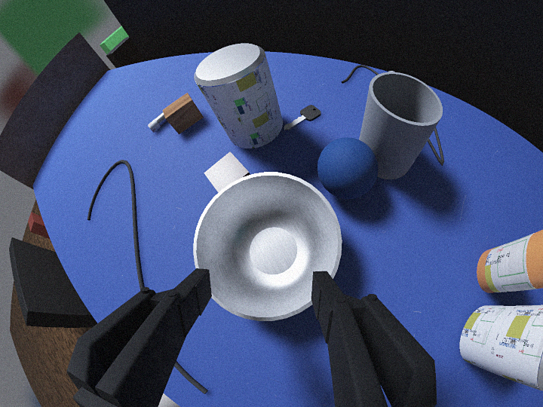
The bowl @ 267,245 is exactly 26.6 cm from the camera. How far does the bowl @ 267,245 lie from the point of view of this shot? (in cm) Along the camera's viewing axis, the bowl @ 267,245 is 26.6 cm out.
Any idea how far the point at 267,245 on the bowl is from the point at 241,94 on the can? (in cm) The straight-line distance between the point at 267,245 on the bowl and the point at 241,94 on the can is 18.4 cm.
